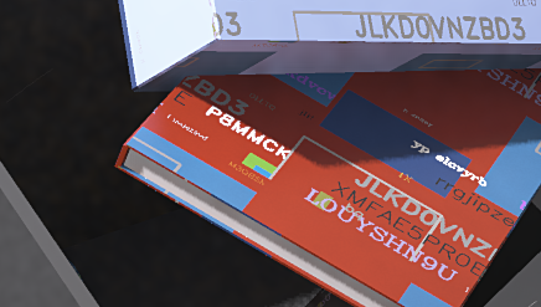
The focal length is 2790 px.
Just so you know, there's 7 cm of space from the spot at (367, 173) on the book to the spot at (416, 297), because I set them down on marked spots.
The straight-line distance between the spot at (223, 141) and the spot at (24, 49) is 23 cm.
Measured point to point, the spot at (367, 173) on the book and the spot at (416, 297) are 7 cm apart.
